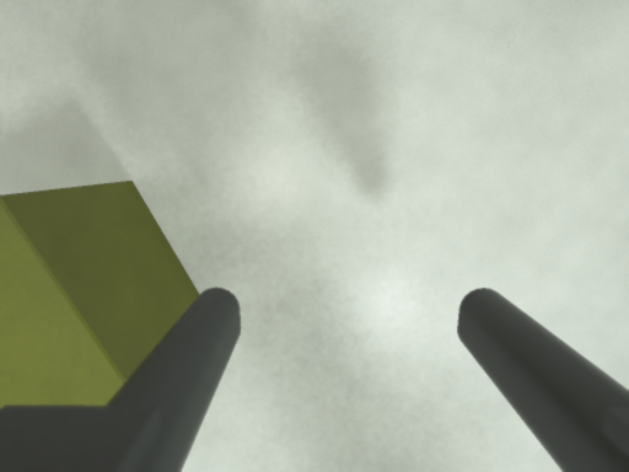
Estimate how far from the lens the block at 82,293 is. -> Approx. 110 mm
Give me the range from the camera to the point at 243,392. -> Approx. 200 mm
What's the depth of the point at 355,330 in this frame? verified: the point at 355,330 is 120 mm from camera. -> 120 mm
